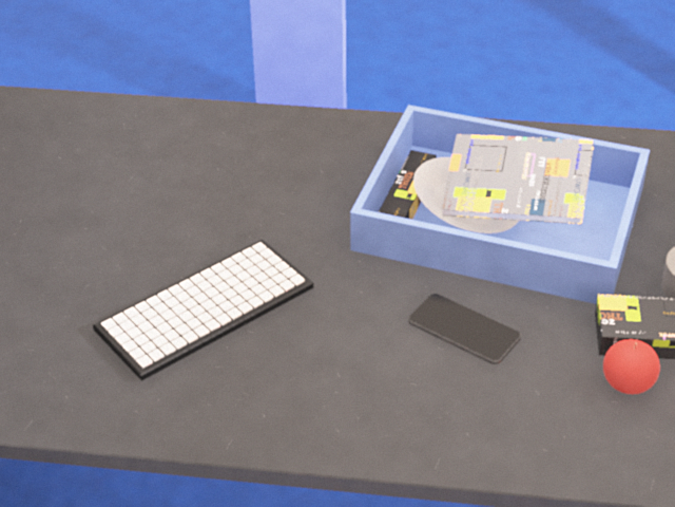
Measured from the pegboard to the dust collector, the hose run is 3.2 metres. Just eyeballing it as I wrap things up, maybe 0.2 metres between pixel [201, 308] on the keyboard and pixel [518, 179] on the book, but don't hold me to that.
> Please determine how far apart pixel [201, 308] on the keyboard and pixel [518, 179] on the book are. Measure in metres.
0.5 metres
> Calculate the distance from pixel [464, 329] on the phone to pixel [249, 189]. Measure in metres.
0.5 metres
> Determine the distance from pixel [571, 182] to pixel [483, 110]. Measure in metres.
1.7 metres
